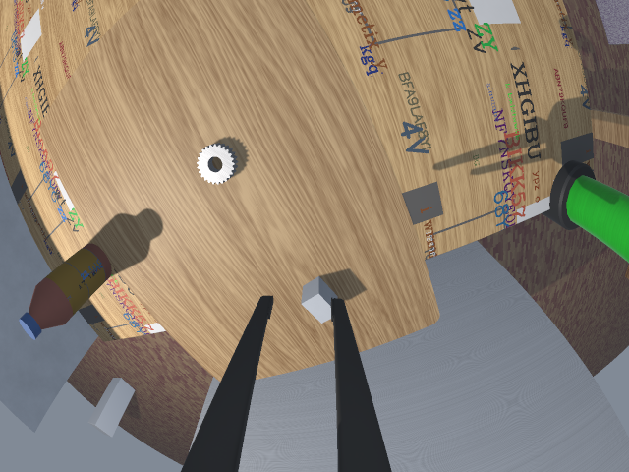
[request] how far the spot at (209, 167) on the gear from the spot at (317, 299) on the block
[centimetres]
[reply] I'd say 16.4 centimeters.
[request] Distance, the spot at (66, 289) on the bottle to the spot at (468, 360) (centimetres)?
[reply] approx 68.3 centimeters
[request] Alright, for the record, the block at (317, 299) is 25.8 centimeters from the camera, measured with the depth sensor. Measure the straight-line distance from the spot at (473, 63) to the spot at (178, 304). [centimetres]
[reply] I get 43.7 centimeters.
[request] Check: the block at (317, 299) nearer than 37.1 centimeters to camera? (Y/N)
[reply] Y
